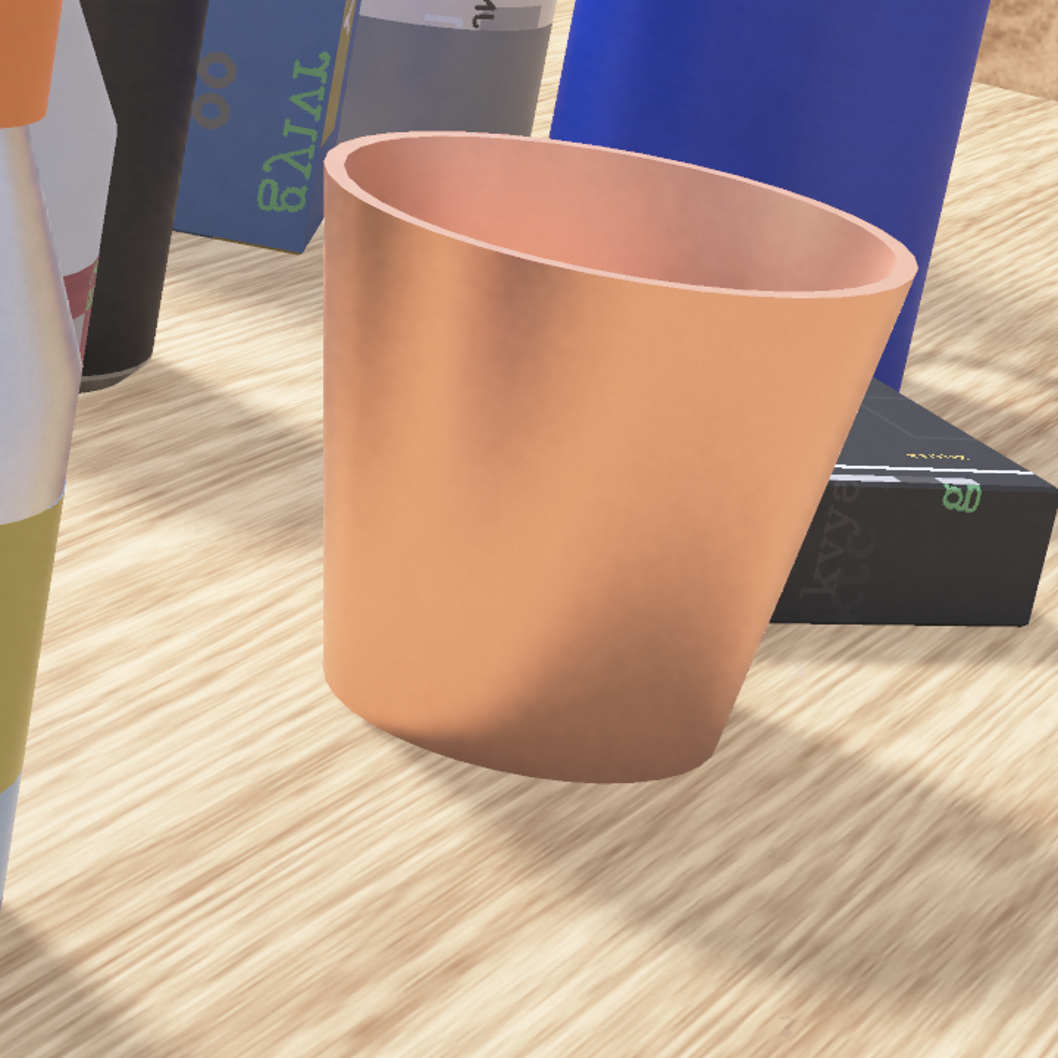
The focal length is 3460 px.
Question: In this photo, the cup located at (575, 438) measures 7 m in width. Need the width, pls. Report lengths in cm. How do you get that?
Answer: 7 m can't be right, so I'll go by the picture.
Depth ≈ 51.1 cm
Endpoints: (324, 416), (816, 508)
Apparent span = √((816 - 324)² + (508 - 416)²) = 501 px
True span = depth × apparent span / focal length = 51.1 × 501 / 3460 = 7.4 cm
